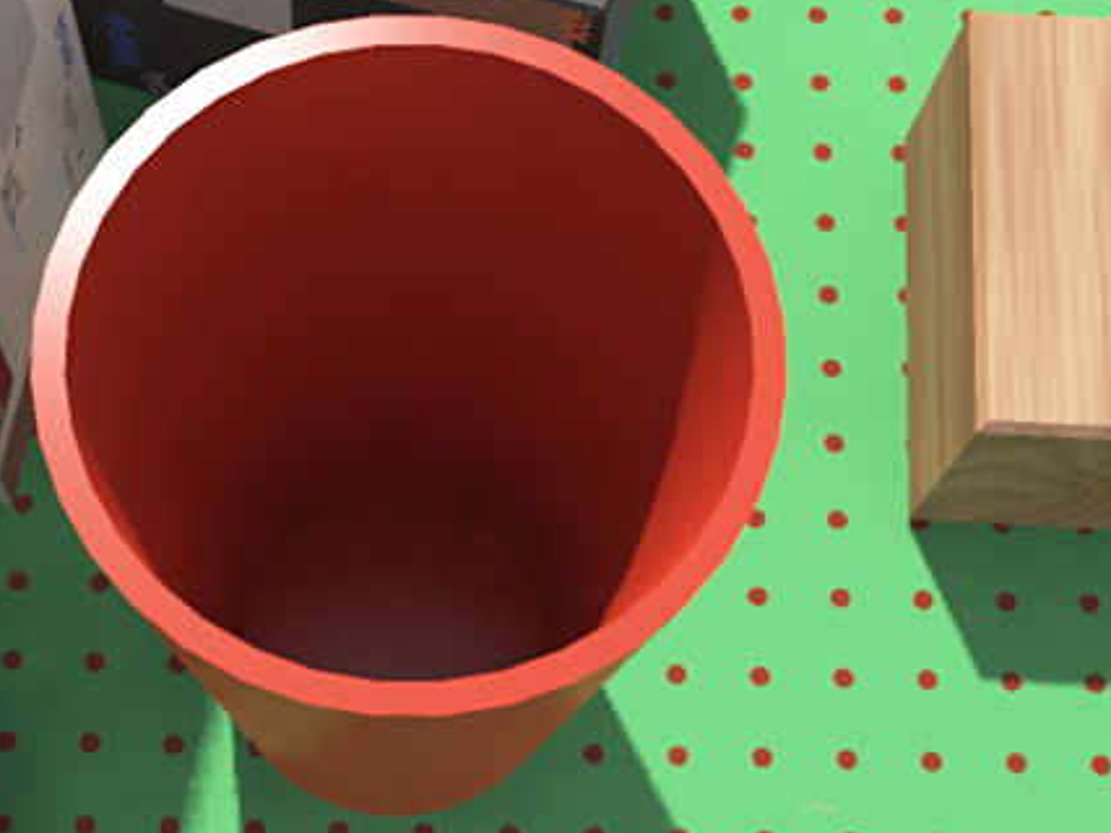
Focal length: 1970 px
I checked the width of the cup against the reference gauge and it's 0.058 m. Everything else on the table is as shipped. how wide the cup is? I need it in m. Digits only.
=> 0.058
